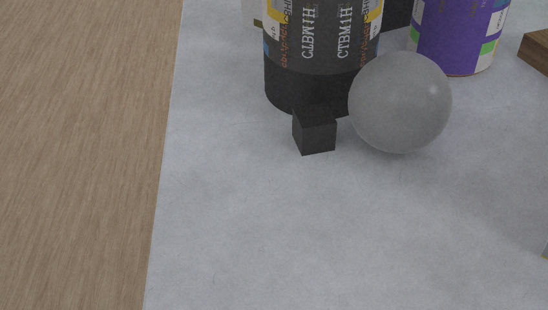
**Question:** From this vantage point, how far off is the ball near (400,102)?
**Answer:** The camera is 30.8 cm from the ball near (400,102).

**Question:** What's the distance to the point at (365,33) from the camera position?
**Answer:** I'd estimate 34.8 cm.

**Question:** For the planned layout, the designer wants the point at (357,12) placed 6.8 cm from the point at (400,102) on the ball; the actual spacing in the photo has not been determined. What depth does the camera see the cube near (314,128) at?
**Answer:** About 34 cm.

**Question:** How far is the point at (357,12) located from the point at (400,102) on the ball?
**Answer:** 7 cm or so.

